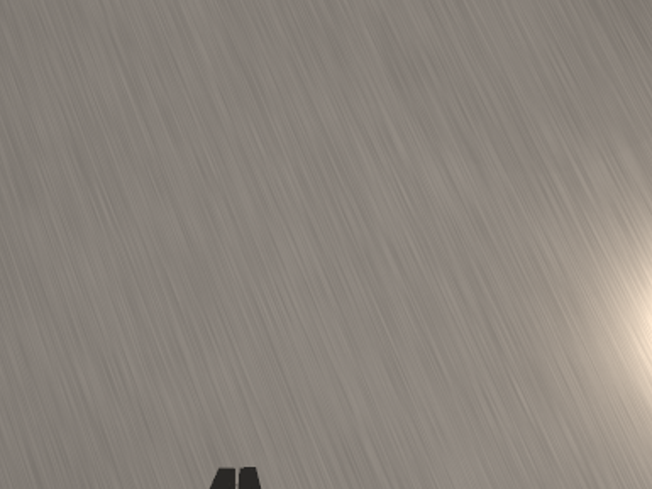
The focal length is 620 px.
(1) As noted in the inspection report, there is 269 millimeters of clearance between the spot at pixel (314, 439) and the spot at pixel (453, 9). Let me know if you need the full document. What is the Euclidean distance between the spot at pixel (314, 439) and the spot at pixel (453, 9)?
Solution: 269 millimeters
